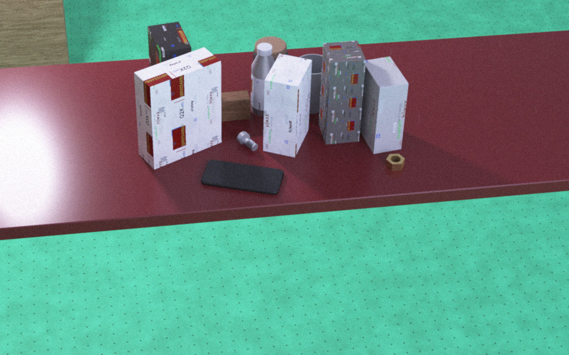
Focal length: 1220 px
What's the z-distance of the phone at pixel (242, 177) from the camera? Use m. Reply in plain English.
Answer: About 2.34m from the camera.
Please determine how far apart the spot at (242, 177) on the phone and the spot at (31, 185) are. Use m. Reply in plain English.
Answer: Just about 0.4m.
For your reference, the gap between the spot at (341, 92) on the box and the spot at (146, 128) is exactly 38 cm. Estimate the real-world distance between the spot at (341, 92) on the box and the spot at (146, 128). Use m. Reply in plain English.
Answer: Straight line: 0.38m.
